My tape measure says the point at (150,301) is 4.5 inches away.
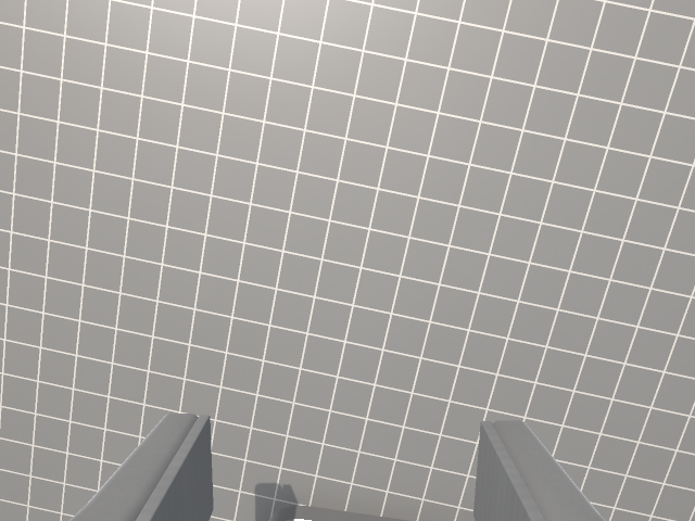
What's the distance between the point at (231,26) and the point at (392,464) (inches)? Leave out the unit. 4.2
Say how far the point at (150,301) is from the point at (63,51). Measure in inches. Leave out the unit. 2.3
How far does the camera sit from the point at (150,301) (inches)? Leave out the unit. 4.5
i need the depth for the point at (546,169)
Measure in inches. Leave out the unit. 4.1
